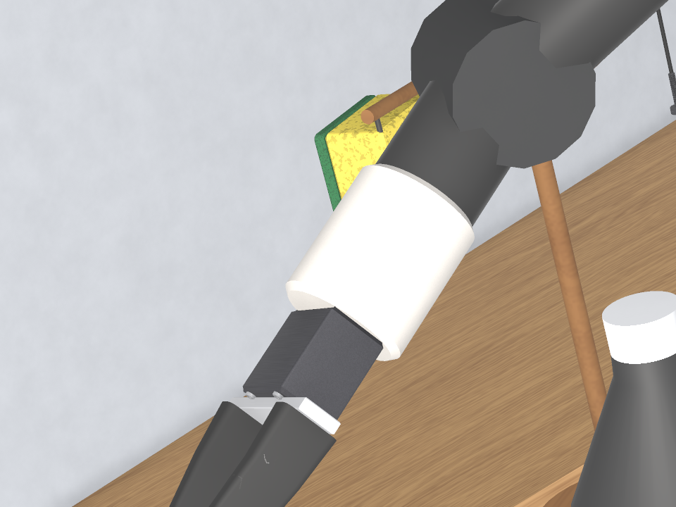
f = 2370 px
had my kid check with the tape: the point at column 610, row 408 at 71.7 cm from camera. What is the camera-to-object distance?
71.7 cm

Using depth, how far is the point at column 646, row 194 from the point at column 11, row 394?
107 cm

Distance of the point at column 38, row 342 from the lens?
294.4 cm

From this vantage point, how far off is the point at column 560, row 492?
112.5 cm

